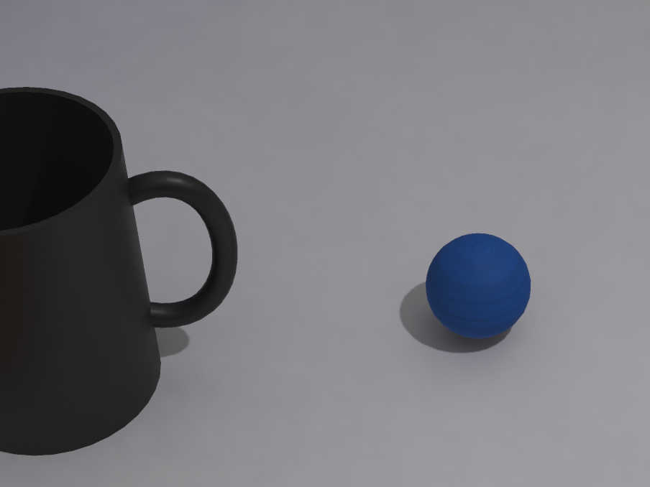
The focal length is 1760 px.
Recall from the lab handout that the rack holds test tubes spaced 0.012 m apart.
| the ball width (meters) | 0.042 |
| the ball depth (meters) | 0.695 |
